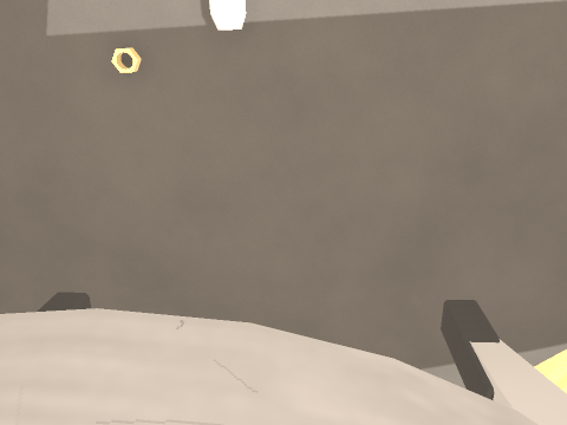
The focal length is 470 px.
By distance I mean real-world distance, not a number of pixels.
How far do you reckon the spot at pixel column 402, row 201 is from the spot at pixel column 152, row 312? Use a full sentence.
The direct distance between the spot at pixel column 402, row 201 and the spot at pixel column 152, row 312 works out to 146 millimeters.
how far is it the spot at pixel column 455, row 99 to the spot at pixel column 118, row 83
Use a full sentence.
Taking depth into account, the spot at pixel column 455, row 99 and the spot at pixel column 118, row 83 are 150 millimeters apart.
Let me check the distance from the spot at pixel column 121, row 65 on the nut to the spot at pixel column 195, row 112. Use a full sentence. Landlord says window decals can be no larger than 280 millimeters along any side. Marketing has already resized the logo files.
The vector from the spot at pixel column 121, row 65 on the nut to the spot at pixel column 195, row 112 has a length of 36 millimeters.
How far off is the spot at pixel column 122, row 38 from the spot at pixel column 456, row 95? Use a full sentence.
In the real scene, the spot at pixel column 456, row 95 and the spot at pixel column 122, row 38 are separated by 147 millimeters, point to point.
